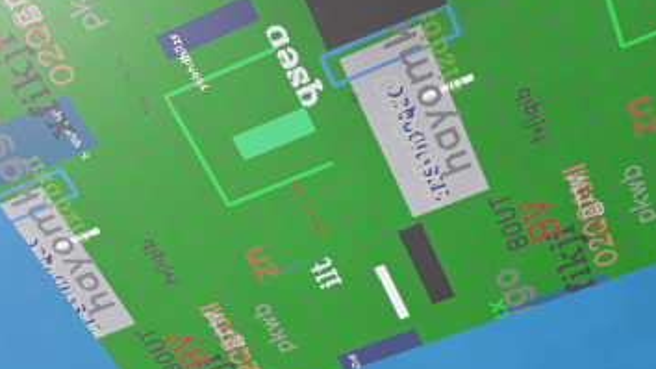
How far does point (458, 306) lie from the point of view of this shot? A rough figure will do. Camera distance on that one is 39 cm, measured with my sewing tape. 39 cm
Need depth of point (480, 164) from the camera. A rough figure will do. 36 cm
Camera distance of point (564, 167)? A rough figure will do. 36 cm
